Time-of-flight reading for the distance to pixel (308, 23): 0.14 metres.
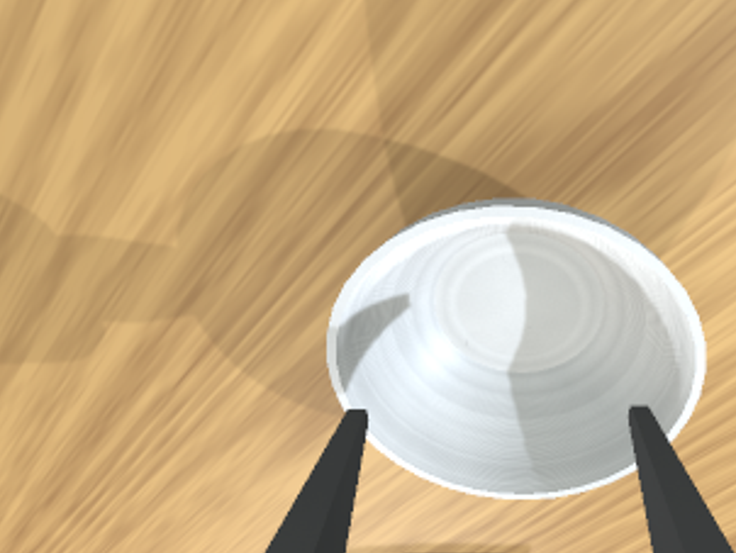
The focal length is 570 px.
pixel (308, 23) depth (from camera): 0.14 metres
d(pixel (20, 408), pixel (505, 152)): 0.201 metres
